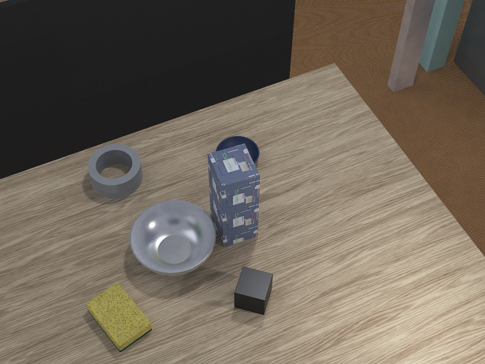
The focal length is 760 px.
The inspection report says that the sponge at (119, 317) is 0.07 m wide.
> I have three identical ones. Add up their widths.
That comes to 0.21 m.
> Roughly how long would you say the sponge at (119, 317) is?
The true length of the sponge at (119, 317), not its pixel size, is 0.11 m.
